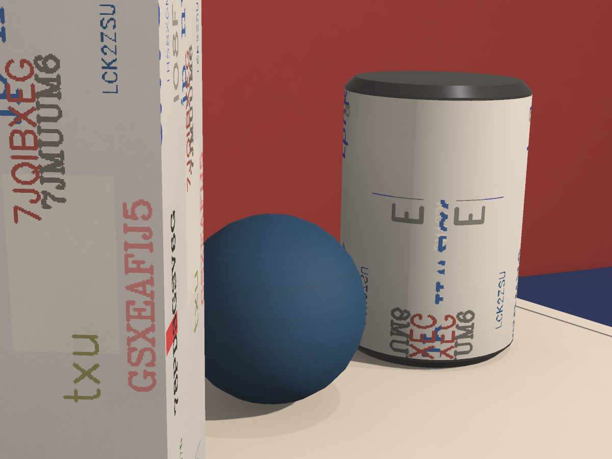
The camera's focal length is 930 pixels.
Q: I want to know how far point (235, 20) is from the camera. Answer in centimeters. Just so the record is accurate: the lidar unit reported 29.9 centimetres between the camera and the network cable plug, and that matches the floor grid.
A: Looks like 277.7 centimetres.
